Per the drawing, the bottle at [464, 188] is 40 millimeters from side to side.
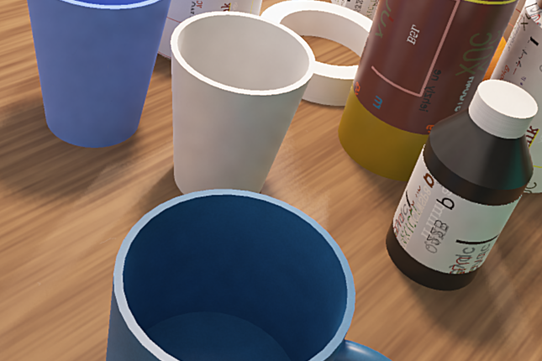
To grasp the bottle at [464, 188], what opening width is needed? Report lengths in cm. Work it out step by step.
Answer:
True size ~ 4.0 cm (from the question)
Answer: 4.0 cm
